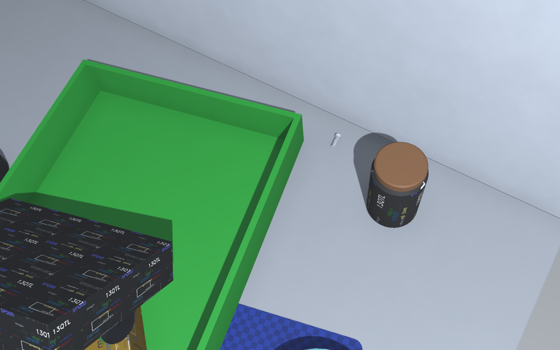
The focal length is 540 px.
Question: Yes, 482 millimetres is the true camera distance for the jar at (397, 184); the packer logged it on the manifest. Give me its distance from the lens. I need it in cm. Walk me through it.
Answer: Depth ≈ 48.2 cm (from the question)
So the depth is 48.2 cm.
